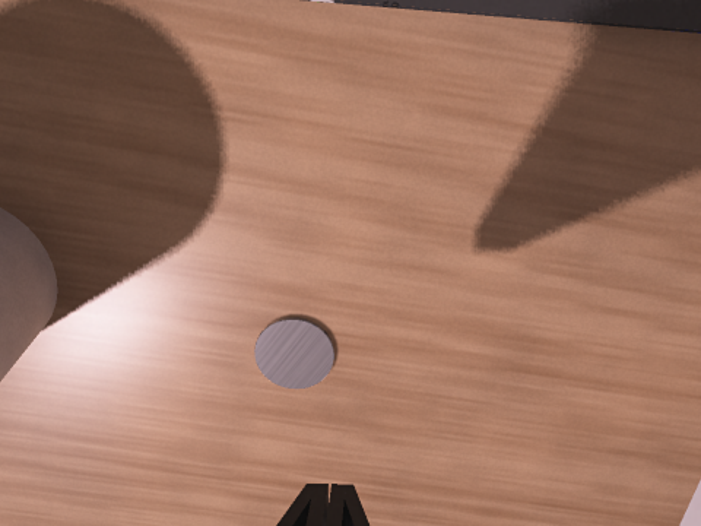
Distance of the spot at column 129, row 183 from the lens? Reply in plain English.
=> The distance from the camera to the spot at column 129, row 183 is 16.6 centimeters.
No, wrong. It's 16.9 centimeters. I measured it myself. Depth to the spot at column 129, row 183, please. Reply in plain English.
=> The z-distance from the camera to the spot at column 129, row 183 is 16.9 centimeters.
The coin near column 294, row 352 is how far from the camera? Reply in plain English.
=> The camera depth at the coin near column 294, row 352 is 18.4 centimeters.
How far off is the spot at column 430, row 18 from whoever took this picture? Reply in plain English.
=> Measured from the camera, the spot at column 430, row 18 is 14.9 centimeters away.
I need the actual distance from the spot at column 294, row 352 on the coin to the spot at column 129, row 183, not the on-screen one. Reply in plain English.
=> As the crow flies, the spot at column 294, row 352 on the coin to the spot at column 129, row 183 is 7.3 centimeters.
